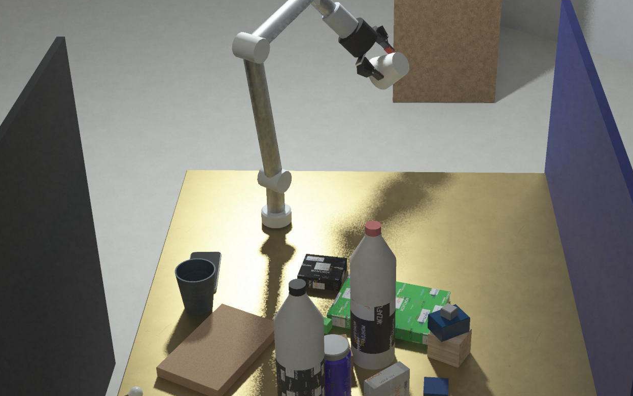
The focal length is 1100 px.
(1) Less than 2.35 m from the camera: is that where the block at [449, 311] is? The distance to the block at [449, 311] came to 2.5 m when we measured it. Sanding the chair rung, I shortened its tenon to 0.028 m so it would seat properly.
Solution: No.
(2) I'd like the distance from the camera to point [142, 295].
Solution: 4.11 m.
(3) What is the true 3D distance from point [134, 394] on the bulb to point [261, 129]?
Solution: 0.79 m.
